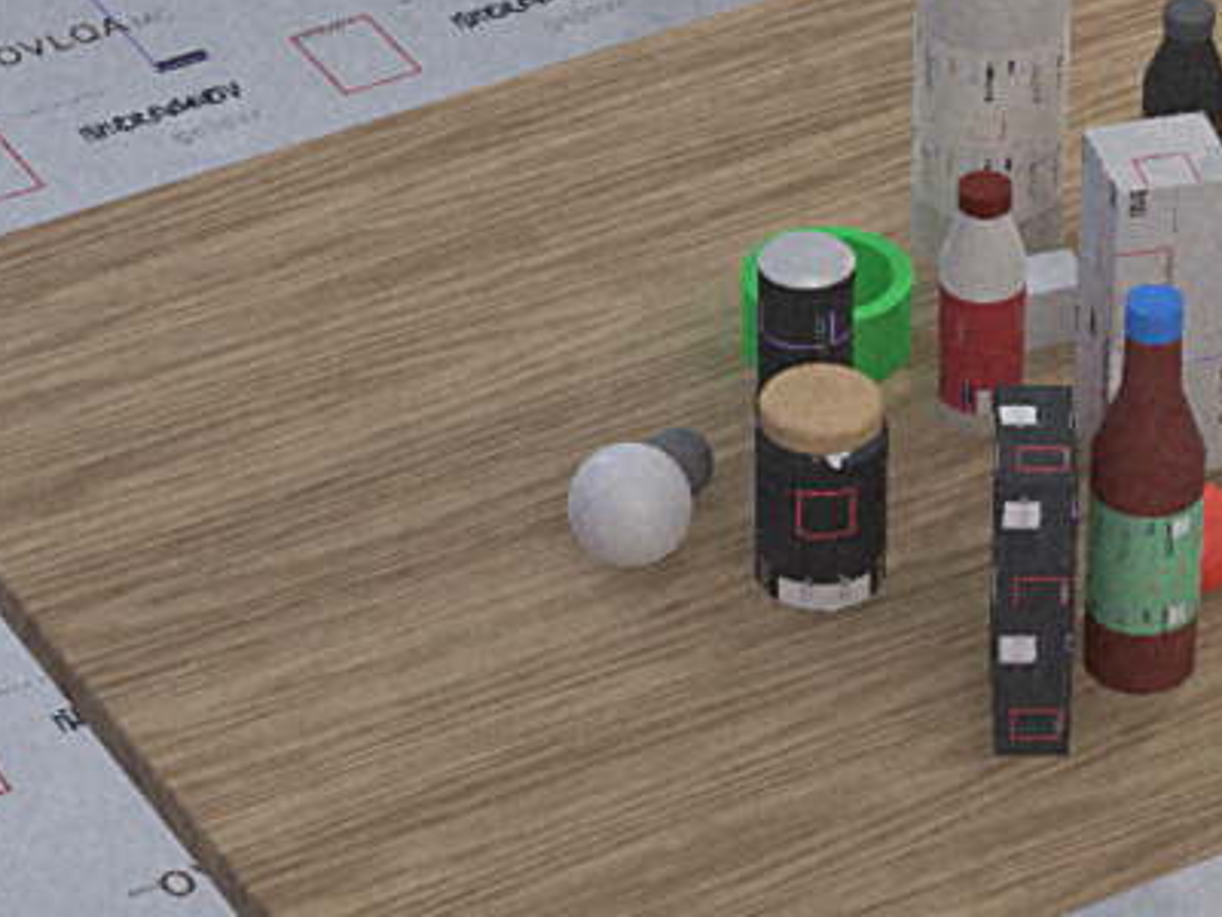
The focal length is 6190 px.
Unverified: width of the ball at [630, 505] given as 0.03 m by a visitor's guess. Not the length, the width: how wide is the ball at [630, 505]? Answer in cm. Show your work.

Depth: about 331.1 cm
Edges: (569, 504), (688, 504)
Apparent size = 688 - 569 = 119 px
True size = depth * apparent size / focal length = 331.1 * 119 / 6190 = 6.4 cm
